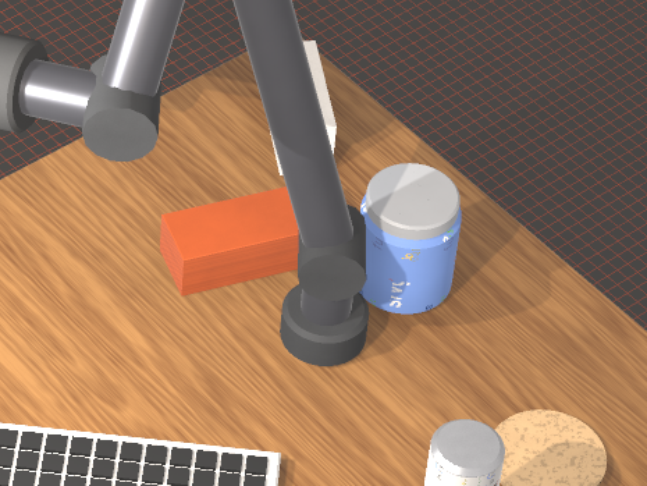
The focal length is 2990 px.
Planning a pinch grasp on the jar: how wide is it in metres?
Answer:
Around 0.07 m
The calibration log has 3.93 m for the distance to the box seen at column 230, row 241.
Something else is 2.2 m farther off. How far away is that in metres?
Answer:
6.13 m
